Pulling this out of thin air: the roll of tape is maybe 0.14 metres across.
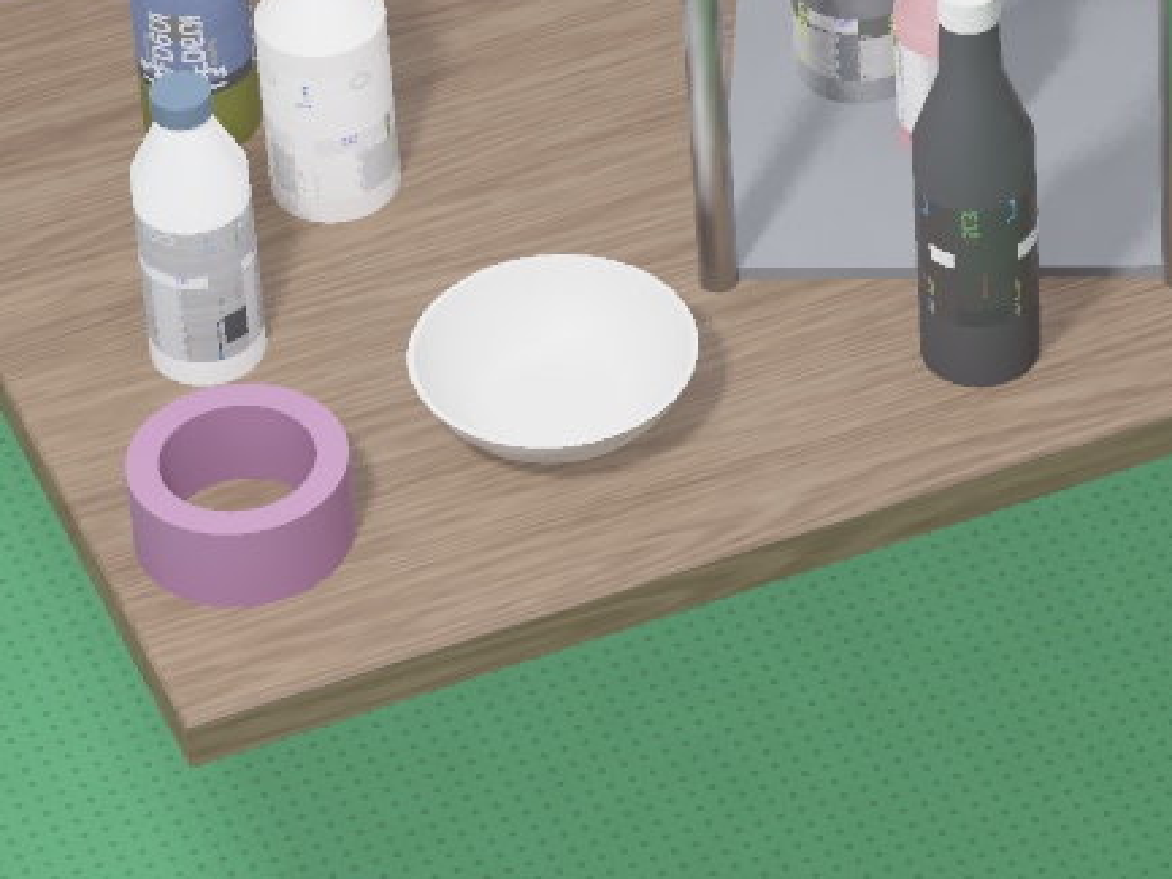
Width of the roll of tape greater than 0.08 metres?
yes
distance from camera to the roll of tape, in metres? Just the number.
4.2
